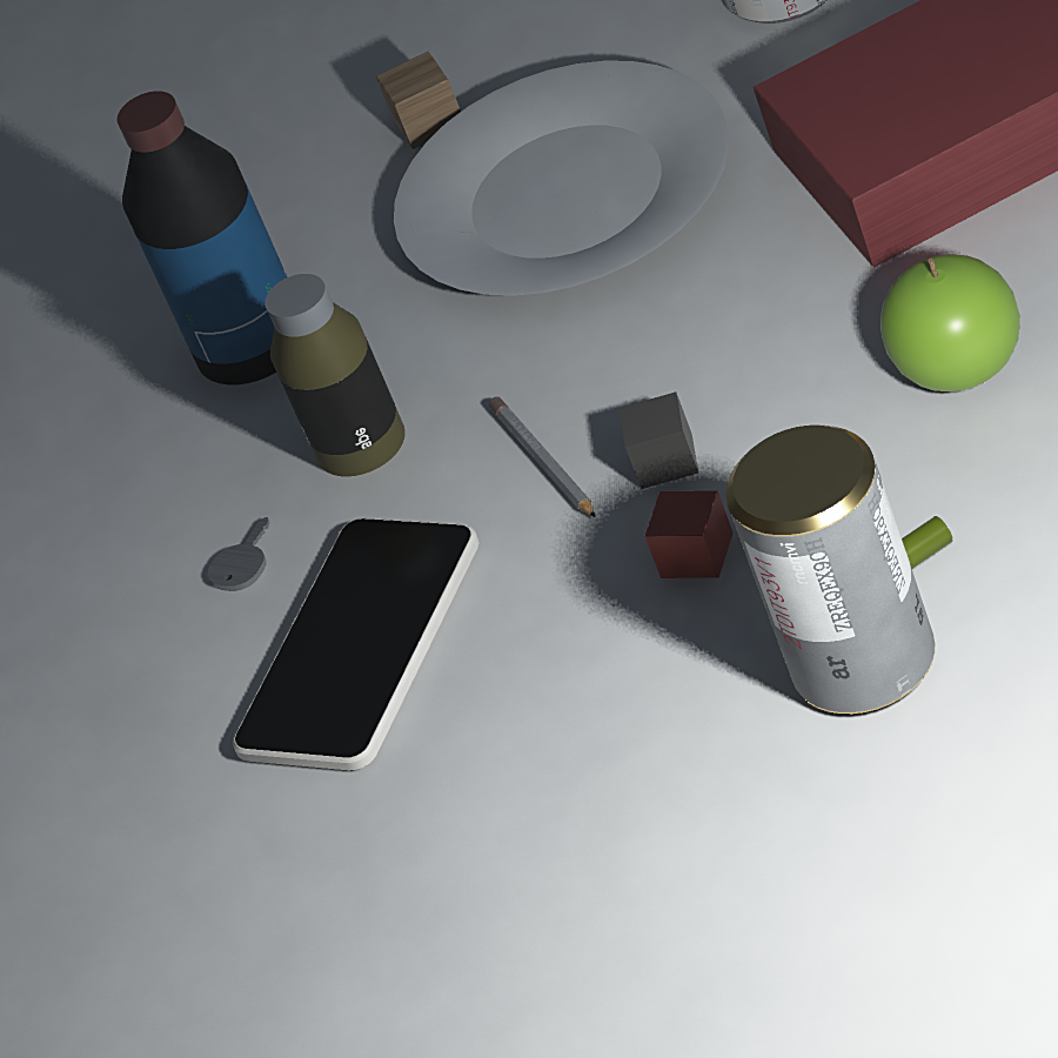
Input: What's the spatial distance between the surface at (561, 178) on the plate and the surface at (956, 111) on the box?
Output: 0.23 meters
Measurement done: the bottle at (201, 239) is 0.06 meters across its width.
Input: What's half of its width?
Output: 0.03 meters
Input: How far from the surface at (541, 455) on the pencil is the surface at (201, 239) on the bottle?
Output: 0.21 meters
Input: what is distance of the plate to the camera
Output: 2.34 meters
